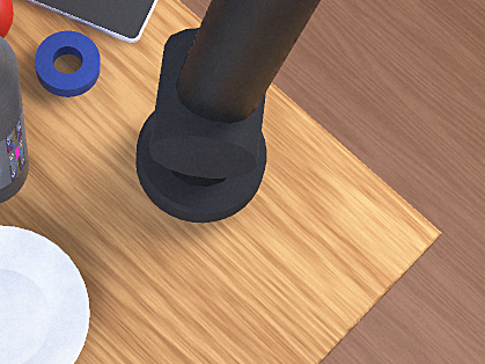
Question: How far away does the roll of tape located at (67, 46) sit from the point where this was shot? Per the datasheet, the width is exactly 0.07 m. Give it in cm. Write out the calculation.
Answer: Actual size ≈ 7.0 cm (from the question)
Endpoints: (35, 64), (100, 64)
Apparent size = 100 − 35 = 65 px
Focal length ≈ 1490 px
Depth = focal length × actual size / apparent size = 1490 × 7.0 / 65 = 160.5 cm
